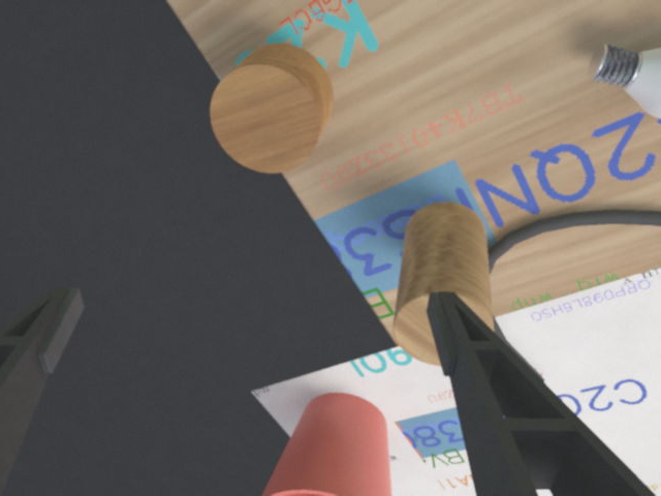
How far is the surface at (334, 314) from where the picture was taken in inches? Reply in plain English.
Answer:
The z-distance from the camera to the surface at (334, 314) is 55 inches.
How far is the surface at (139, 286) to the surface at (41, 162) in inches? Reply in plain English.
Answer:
The direct distance between the surface at (139, 286) and the surface at (41, 162) works out to 15.1 inches.
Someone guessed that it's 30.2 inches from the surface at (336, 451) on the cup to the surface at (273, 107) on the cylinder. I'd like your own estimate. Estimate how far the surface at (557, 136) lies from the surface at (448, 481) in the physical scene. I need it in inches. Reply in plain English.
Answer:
The straight-line distance between the surface at (448, 481) and the surface at (557, 136) is 10.1 inches.
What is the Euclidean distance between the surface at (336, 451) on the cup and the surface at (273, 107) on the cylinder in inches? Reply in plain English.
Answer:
From the surface at (336, 451) on the cup to the surface at (273, 107) on the cylinder it is 7.7 inches.
